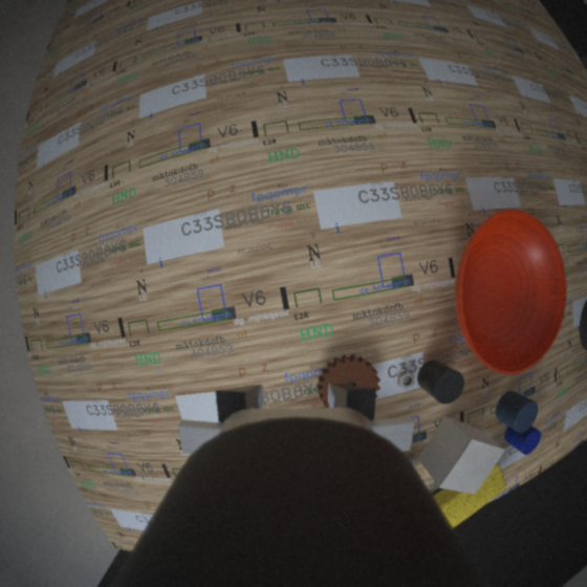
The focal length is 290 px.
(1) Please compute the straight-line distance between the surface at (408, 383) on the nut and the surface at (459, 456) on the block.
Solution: around 3.7 inches
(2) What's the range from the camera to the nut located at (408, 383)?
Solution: around 10.5 inches
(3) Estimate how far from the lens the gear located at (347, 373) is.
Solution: around 10 inches
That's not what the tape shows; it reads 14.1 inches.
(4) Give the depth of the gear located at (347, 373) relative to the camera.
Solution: 14.1 inches
